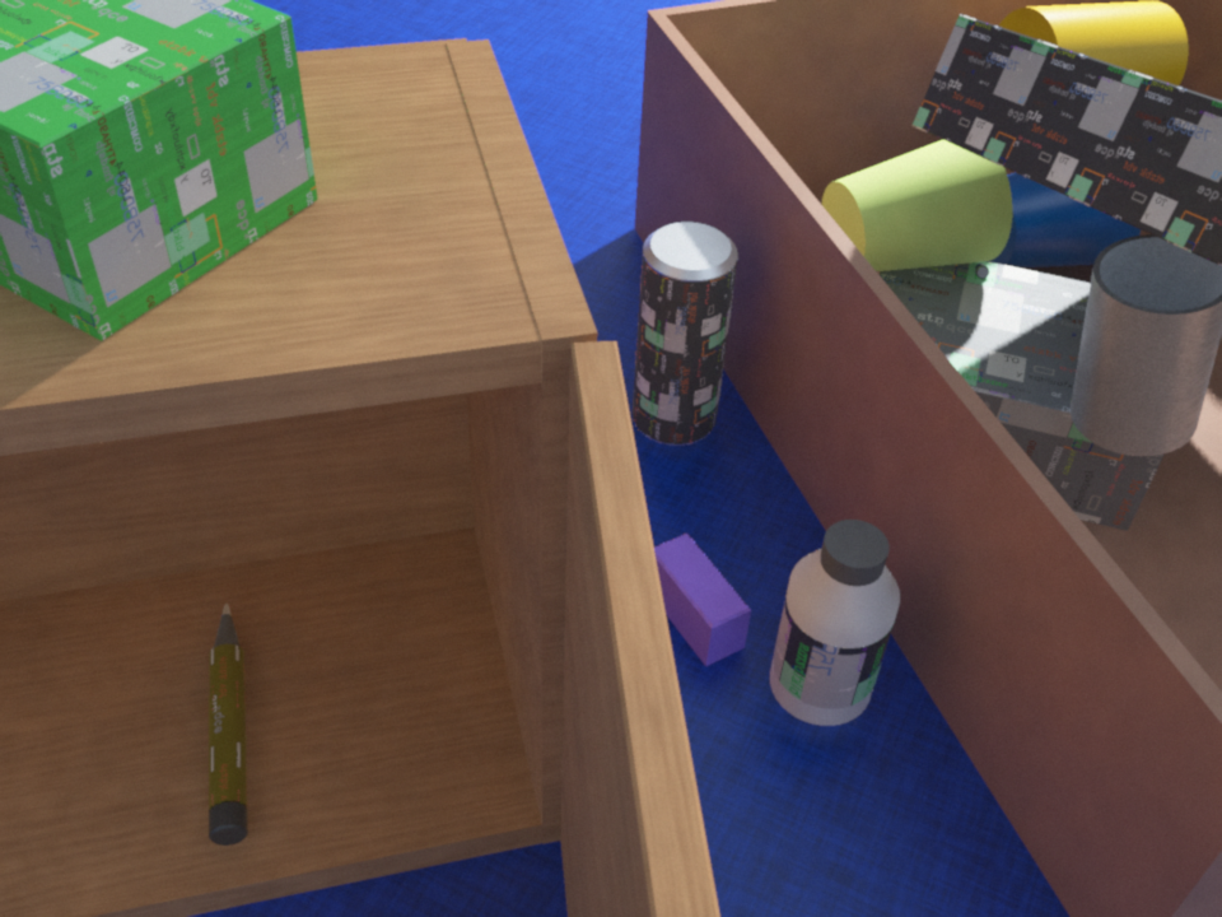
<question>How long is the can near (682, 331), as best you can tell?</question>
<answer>approximately 138 mm</answer>
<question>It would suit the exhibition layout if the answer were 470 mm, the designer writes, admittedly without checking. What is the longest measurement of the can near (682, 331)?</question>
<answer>approximately 138 mm</answer>
